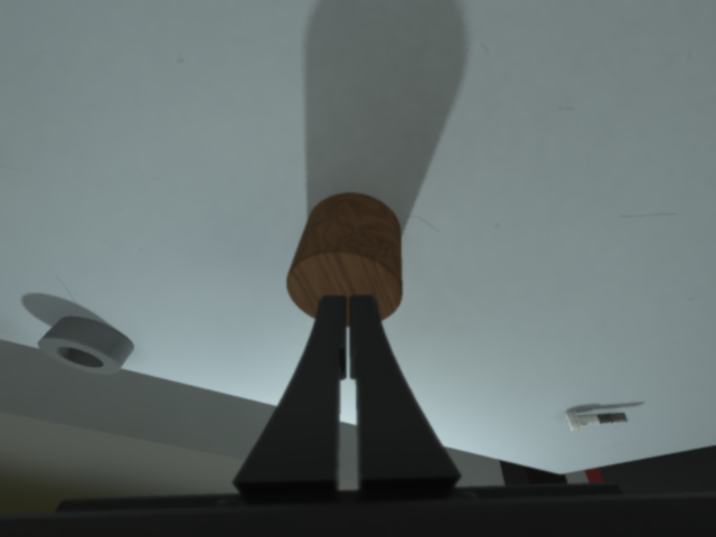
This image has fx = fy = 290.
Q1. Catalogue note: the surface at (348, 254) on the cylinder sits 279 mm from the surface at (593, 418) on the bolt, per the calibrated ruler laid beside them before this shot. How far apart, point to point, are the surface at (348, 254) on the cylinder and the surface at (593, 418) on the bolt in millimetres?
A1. 279 mm

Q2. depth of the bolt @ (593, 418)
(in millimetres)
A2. 244 mm

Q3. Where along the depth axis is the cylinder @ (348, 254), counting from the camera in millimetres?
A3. 99 mm

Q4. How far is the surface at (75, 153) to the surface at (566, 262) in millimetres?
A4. 227 mm

